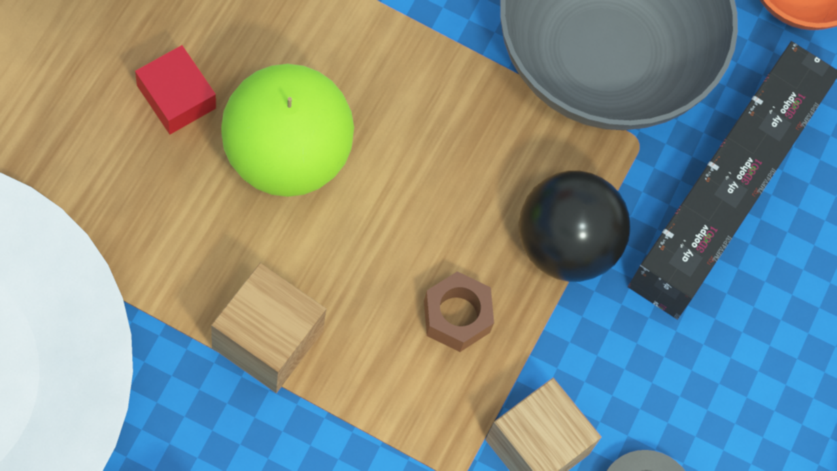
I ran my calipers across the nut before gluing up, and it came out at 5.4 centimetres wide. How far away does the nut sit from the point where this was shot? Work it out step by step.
Actual size = 5.4 cm, as given
Edges: (425, 295), (491, 327)
Size in pixels = √((491 − 425)² + (327 − 295)²) = 73 px
Focal length ≈ 2000 px
Distance = focal length × actual size ÷ size in pixels = 2000 × 5.4 ÷ 73 = 147.9 cm
